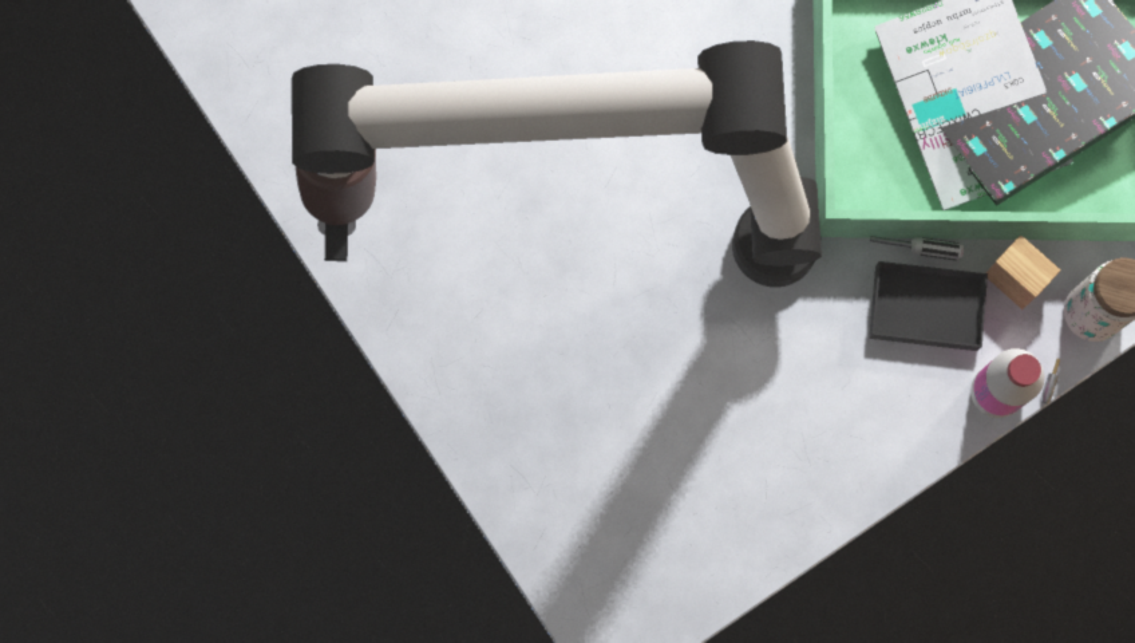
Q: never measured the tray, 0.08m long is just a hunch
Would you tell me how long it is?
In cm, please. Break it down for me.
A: Distance ≈ 202.8 cm
Edges: (873, 299), (984, 312)
Size in the image = √((984 - 873)² + (312 - 299)²) = 112 px
Focal length ≈ 1980 px
True size = distance · size in the image / focal length = 202.8 · 112 / 1980 = 11.5 cm
